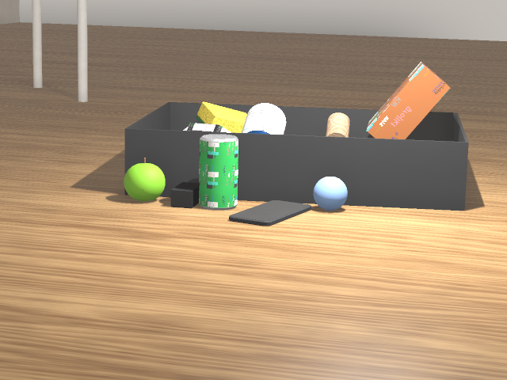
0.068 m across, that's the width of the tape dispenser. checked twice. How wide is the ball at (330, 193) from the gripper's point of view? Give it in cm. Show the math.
Depth ≈ 198.4 cm
Opposite edges: (313, 193), (347, 193)
Apparent size = 347 - 313 = 34 px
Focal length ≈ 1170 px
Real size = depth · apparent size / focal length = 198.4 · 34 / 1170 = 5.8 cm
